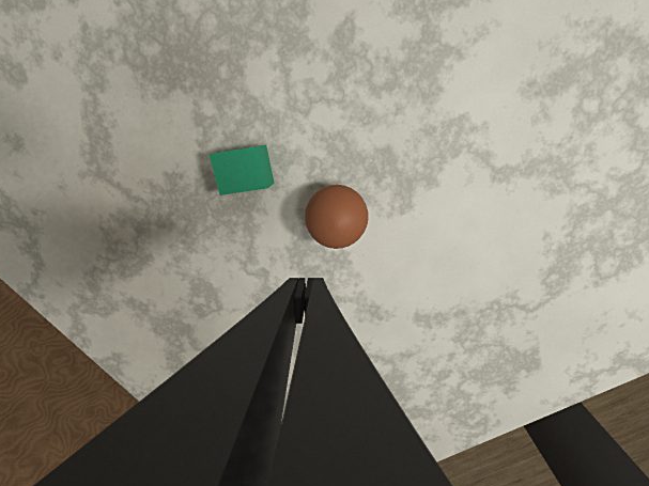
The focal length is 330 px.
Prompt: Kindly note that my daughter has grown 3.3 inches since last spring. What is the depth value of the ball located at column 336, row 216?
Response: approx. 7.9 inches

